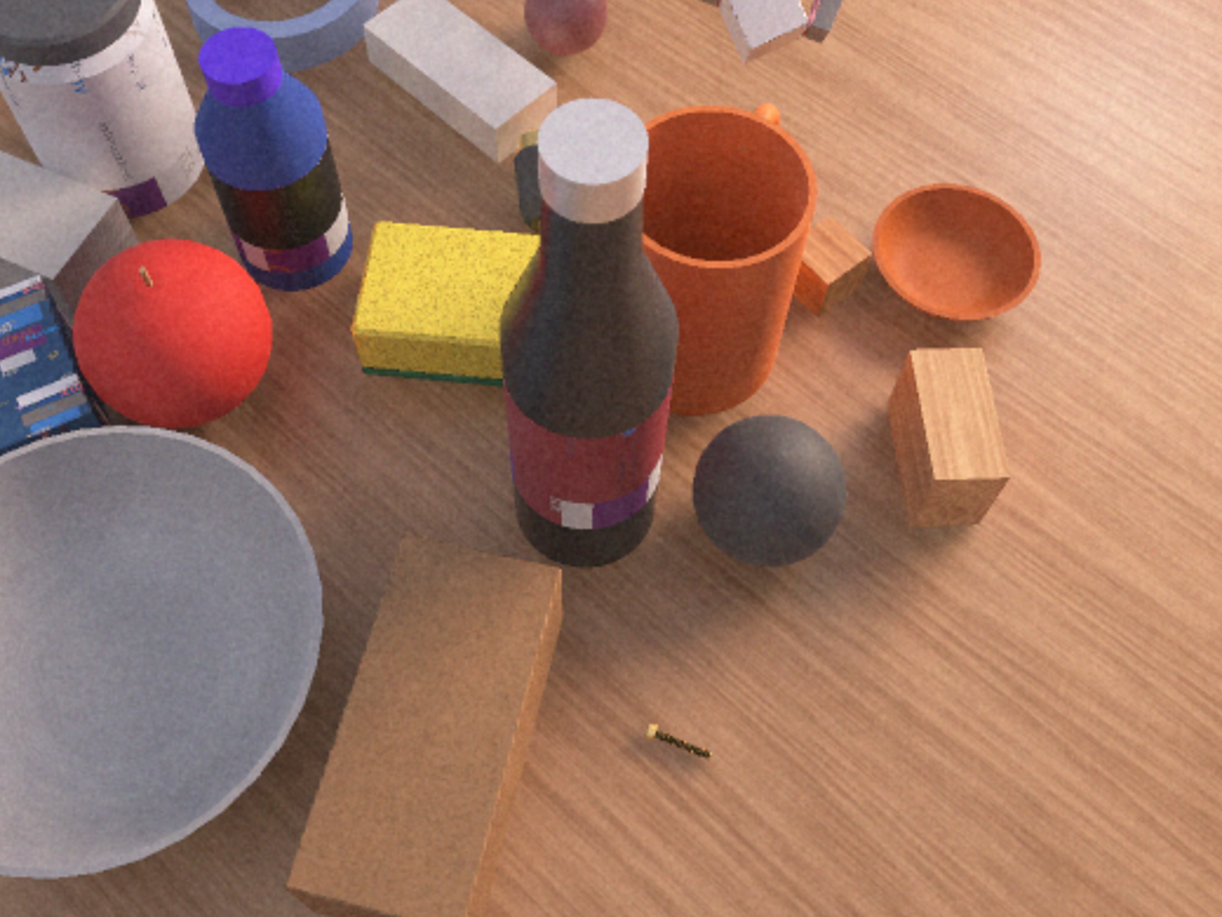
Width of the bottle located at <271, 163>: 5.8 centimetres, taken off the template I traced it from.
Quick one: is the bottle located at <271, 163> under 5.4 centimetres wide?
no
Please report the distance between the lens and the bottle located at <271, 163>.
The depth is 60.6 centimetres.
